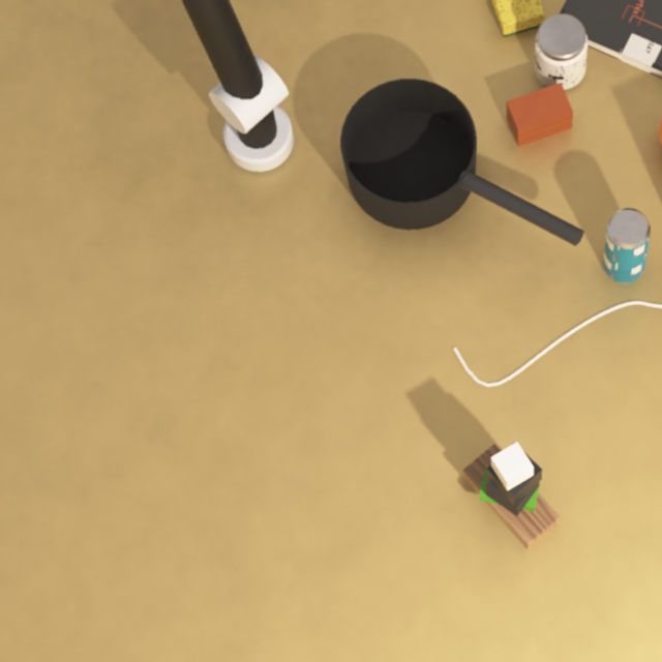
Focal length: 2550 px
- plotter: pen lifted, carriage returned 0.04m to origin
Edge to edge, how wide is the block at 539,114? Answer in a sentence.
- I'd put it at 0.08m.
